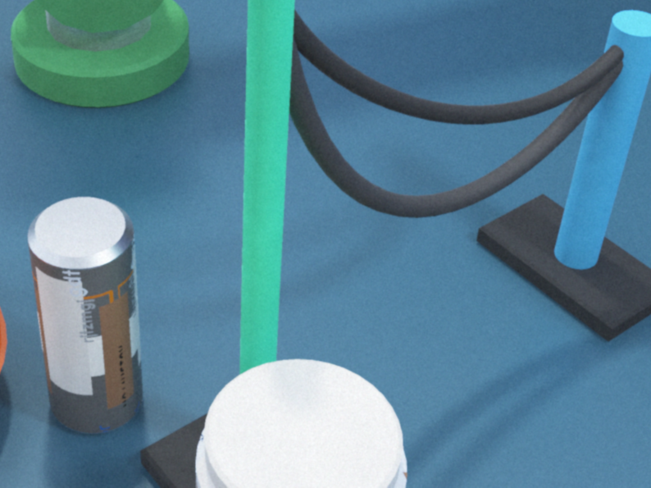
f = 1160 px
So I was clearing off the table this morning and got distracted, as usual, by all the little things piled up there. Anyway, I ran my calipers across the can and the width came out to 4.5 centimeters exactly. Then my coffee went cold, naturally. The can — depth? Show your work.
Real size = 4.5 cm (from the question)
Edge pixels: (38, 321), (138, 309)
Apparent size = sqrt((138 - 38)**2 + (321 - 309)**2) = 101 px
Depth = focal length * real size / apparent size = 1160 * 4.5 / 101 = 51.7 cm
